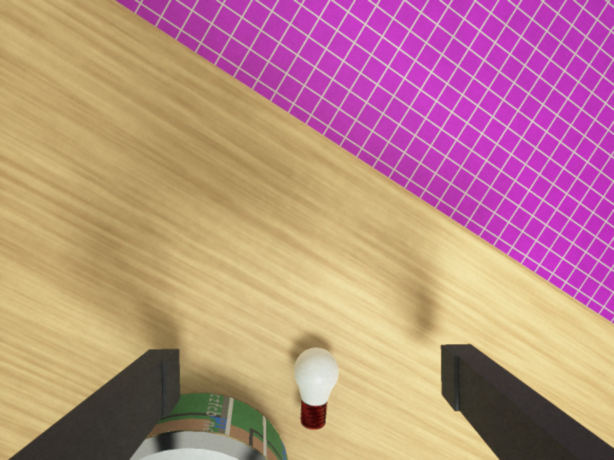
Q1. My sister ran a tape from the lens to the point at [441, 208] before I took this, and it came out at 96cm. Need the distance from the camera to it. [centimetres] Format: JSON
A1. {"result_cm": 96}

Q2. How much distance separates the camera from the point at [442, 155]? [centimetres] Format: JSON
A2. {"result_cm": 94}

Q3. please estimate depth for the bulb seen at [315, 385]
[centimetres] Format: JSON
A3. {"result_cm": 17}

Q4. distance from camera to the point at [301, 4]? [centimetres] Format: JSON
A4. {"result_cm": 85}

